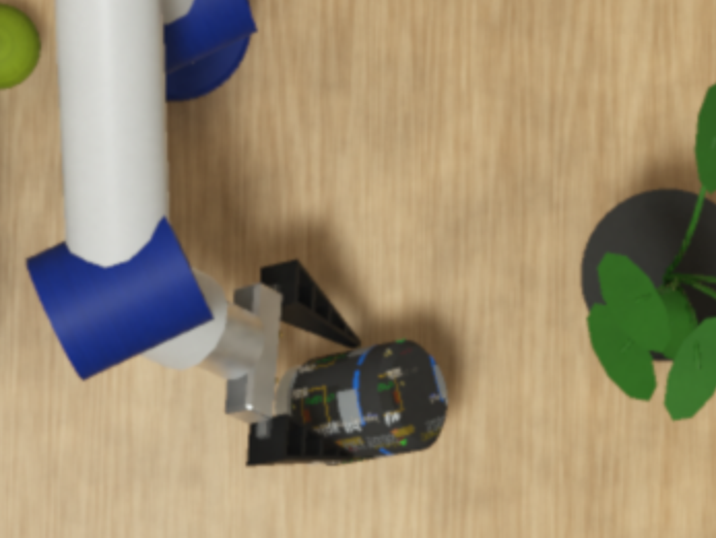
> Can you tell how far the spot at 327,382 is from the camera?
6.9 feet.
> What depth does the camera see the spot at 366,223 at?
7.3 feet.
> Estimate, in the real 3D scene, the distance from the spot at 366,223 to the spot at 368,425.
0.6 feet.
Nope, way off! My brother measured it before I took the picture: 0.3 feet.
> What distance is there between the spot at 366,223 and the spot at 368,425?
0.3 feet.
